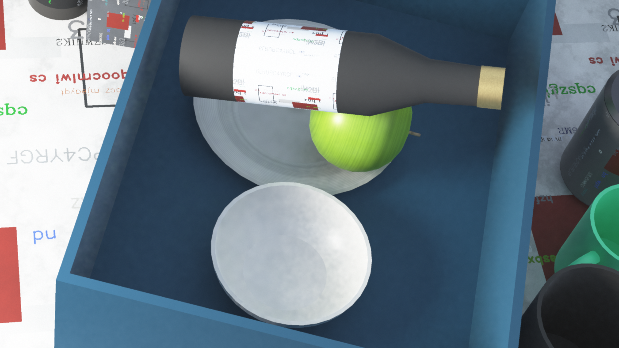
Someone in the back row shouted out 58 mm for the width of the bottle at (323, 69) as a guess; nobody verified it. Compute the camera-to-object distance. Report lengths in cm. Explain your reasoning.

Actual size ≈ 5.9 cm
Endpoints: (337, 112), (345, 30)
Apparent size = √((345 - 337)² + (112 - 30)²) = 82 px
Focal length ≈ 1300 px
Depth = focal length × actual size / apparent size = 1300 × 5.9 / 82 = 93.5 cm
